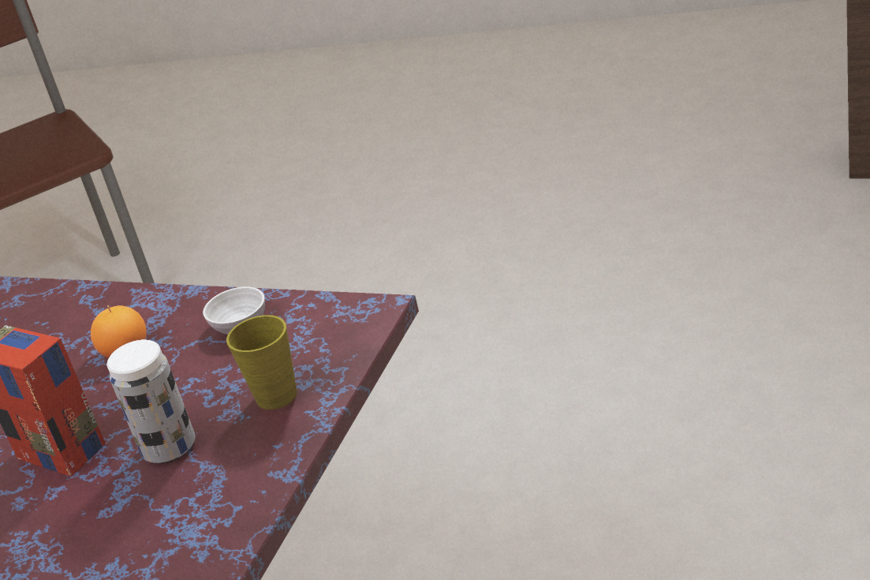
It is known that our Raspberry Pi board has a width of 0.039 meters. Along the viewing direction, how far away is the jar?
1.4 meters.
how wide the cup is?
0.06 meters.
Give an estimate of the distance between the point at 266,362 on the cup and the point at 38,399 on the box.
0.27 meters.
